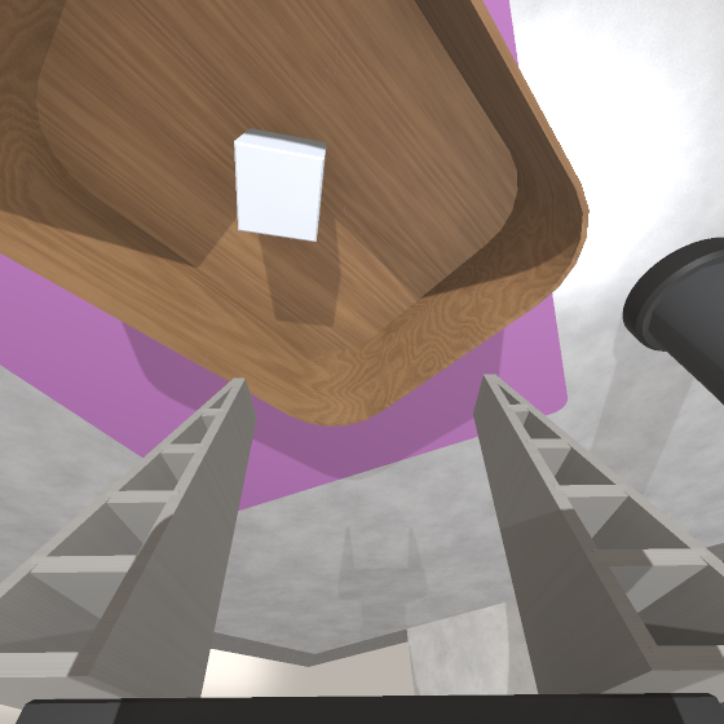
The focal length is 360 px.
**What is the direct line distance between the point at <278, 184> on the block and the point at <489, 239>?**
About 14.5 cm

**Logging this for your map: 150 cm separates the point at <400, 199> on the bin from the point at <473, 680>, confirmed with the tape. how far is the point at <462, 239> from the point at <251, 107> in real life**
About 14.8 cm

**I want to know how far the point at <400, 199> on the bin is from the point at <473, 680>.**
150 cm

